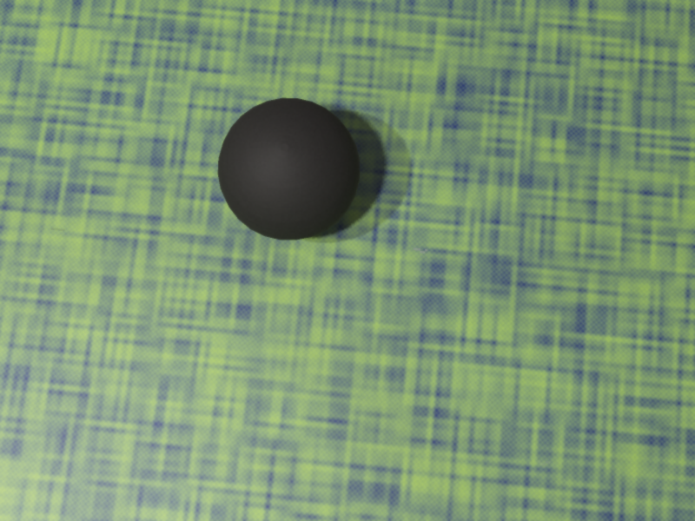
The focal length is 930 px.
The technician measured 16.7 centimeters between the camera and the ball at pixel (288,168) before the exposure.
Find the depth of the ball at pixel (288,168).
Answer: 16.7 centimeters
